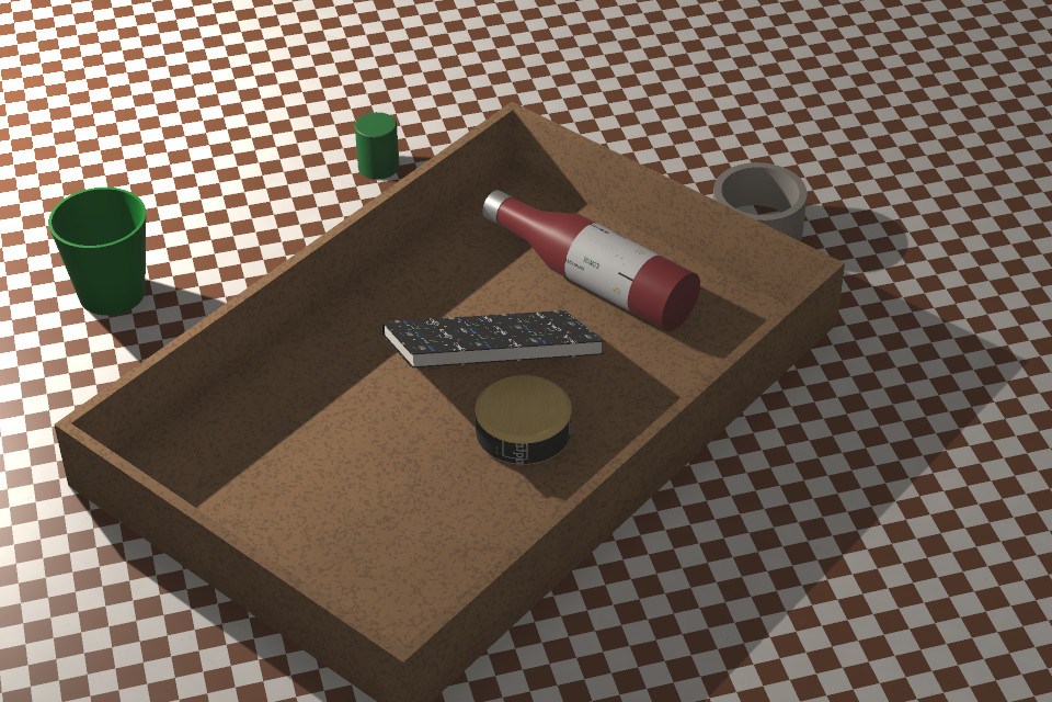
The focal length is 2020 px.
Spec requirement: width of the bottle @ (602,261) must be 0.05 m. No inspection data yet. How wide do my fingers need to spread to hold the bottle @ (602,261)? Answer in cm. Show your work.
Distance from the camera ≈ 191.3 cm
Endpoints: (575, 281), (603, 226)
Size in pixels = √((603 − 575)² + (281 − 226)²) = 62 px
Actual size = distance from the camera × size in pixels ÷ focal length = 191.3 × 62 ÷ 2020 = 5.9 cm
